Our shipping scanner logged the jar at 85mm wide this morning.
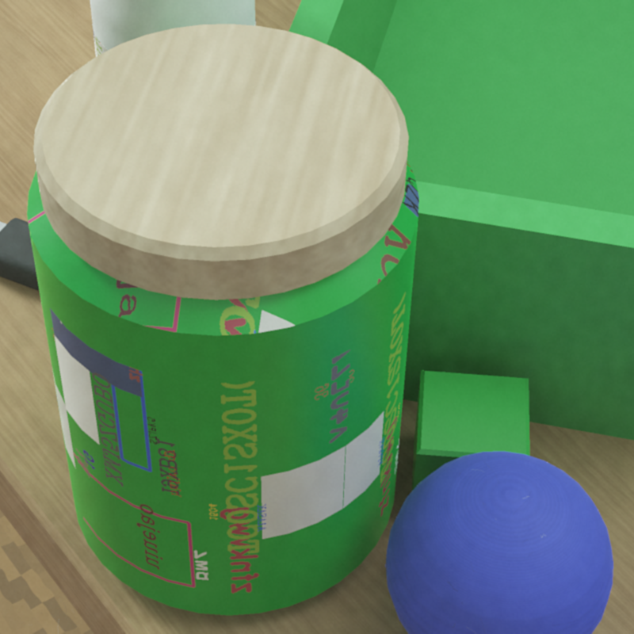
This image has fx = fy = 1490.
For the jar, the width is 85mm.
